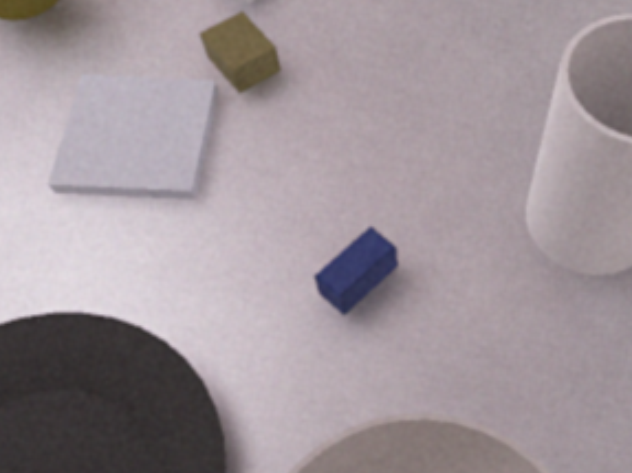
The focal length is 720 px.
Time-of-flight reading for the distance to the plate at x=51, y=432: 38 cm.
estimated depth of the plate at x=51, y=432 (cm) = 38
